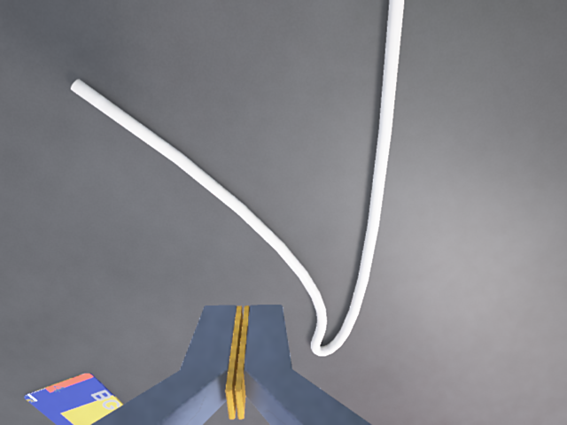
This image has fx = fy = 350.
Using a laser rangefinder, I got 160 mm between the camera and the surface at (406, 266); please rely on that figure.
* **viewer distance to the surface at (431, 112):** 129 mm.
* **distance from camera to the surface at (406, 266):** 160 mm.
